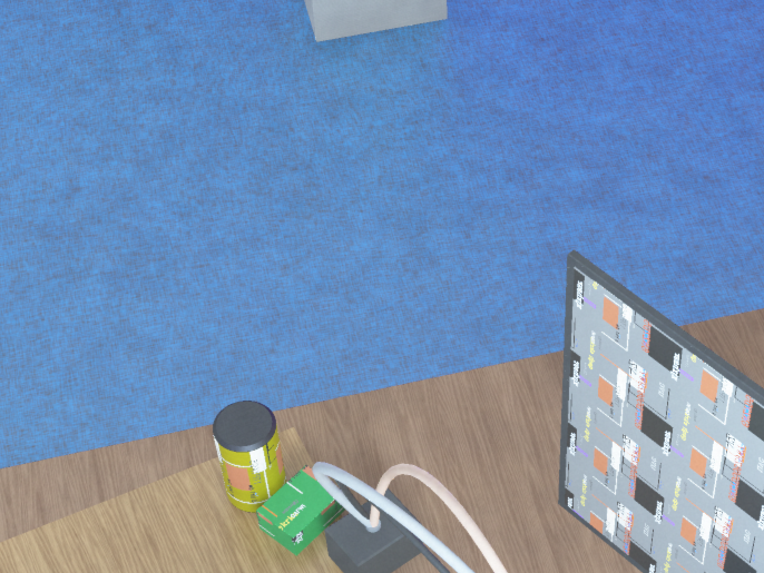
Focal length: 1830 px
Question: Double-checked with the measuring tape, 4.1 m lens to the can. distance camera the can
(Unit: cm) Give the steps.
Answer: Depth ~ 410.0 cm (as stated)
So the depth is 410.0 cm.
